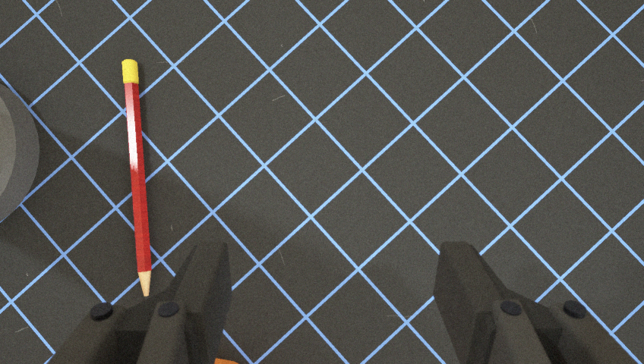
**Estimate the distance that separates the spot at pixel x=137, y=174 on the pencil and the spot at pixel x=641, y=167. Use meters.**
0.269m.

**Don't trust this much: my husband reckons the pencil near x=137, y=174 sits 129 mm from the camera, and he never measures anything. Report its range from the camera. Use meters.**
0.219m.

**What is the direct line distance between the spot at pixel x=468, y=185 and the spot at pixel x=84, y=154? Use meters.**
0.211m.

